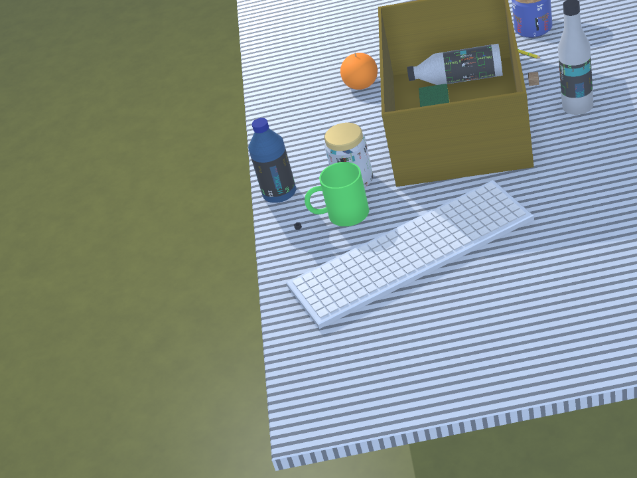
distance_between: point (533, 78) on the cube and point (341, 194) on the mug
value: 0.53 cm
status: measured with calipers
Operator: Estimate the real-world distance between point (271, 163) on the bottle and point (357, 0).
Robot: 0.74 meters
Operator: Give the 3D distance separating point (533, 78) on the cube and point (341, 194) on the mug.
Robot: 0.53 cm can't be right. It looks like about 0.53 meters.
